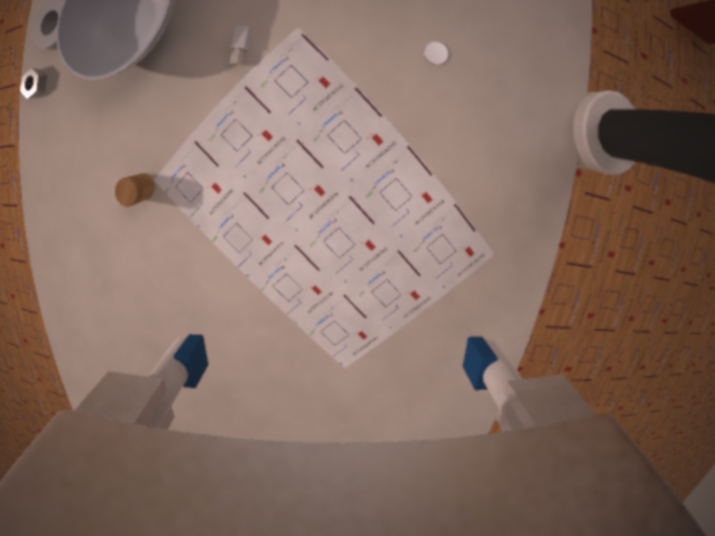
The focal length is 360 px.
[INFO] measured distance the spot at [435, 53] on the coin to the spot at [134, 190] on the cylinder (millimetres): 310
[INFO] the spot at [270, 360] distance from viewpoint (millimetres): 403
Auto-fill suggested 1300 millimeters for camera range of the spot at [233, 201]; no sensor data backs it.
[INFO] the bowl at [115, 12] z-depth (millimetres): 252
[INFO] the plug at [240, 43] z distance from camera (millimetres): 272
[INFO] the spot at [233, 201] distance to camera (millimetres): 336
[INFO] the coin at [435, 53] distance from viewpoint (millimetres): 288
